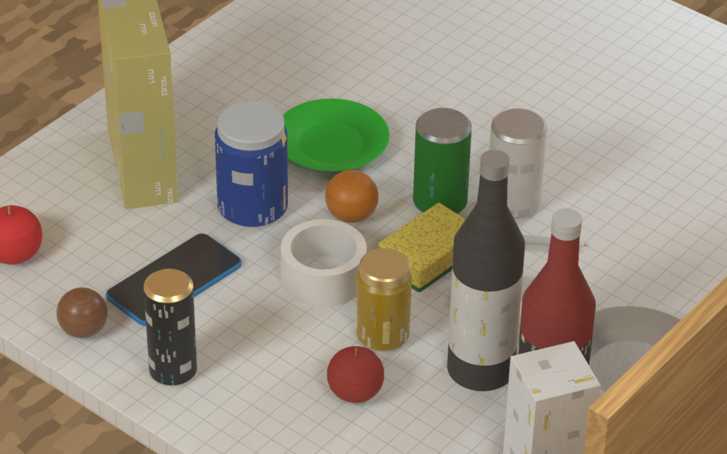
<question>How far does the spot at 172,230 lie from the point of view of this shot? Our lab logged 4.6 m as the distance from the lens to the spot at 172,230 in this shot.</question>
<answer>4.6 m</answer>
